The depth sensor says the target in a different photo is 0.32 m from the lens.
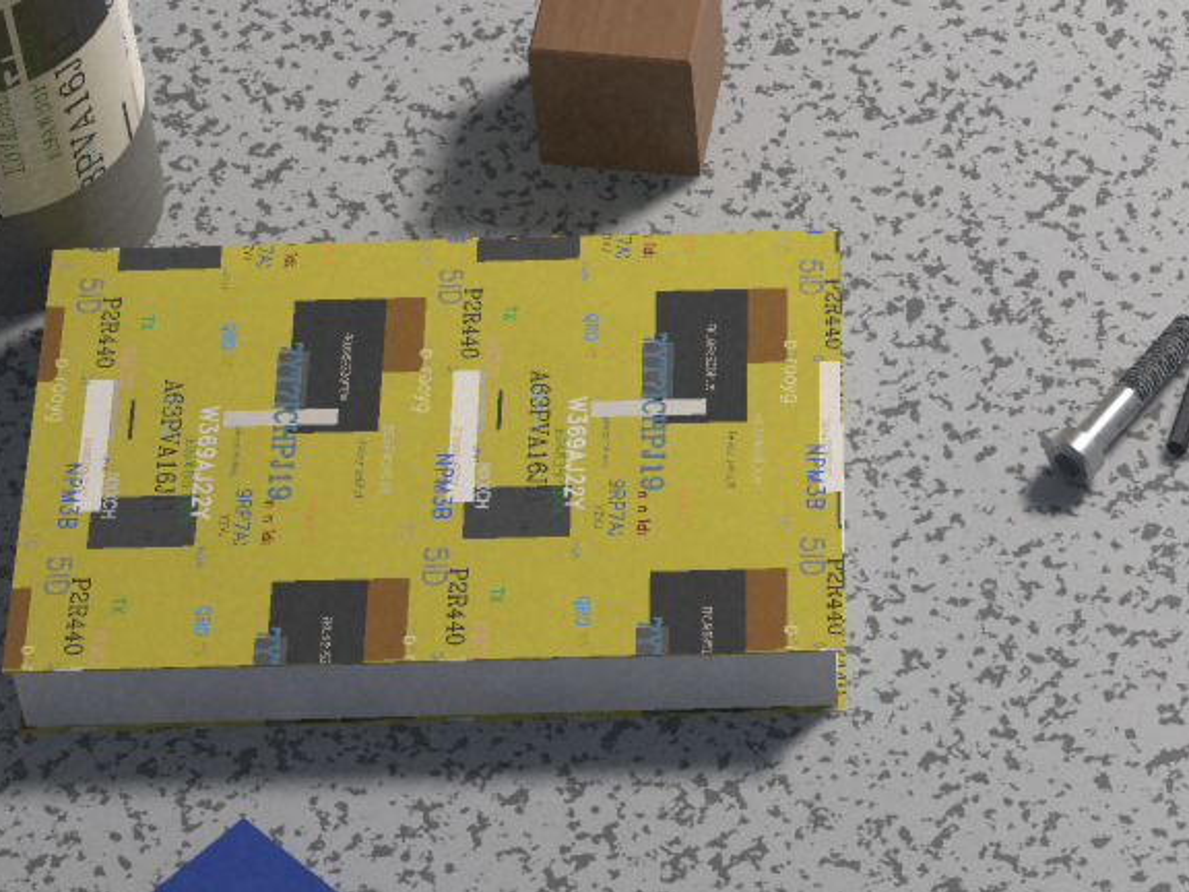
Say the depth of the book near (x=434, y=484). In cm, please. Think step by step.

True size ≈ 22.0 cm
Edges: (23, 491), (842, 470)
Size in pixels = √((842 − 23)² + (491 − 470)²) = 819 px
Focal length ≈ 4890 px
Depth = focal length × true size / size in pixels = 4890 × 22.0 / 819 = 131.4 cm
